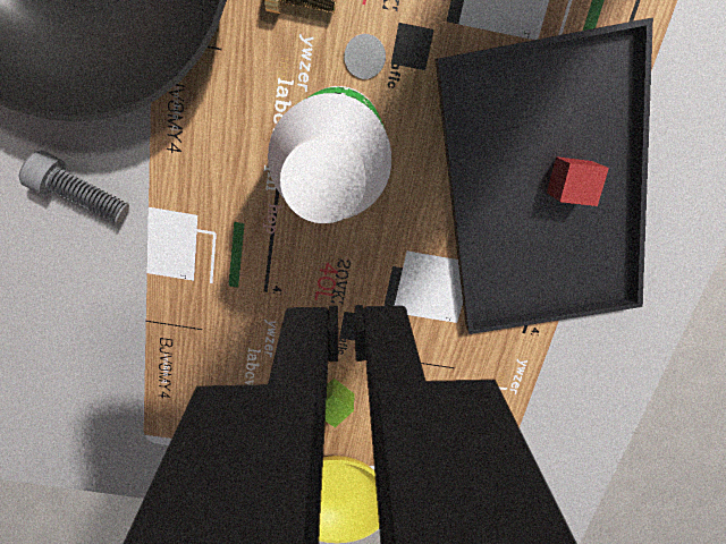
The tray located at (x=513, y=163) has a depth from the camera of 31.8 cm.
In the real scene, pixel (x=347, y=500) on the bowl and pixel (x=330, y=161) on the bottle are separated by 33.8 cm, point to point.
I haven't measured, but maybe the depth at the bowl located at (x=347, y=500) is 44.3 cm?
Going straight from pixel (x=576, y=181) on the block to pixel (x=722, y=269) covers 123.6 cm.
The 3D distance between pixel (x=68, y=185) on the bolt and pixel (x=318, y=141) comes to 21.3 cm.
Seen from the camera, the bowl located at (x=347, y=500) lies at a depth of 42.2 cm.
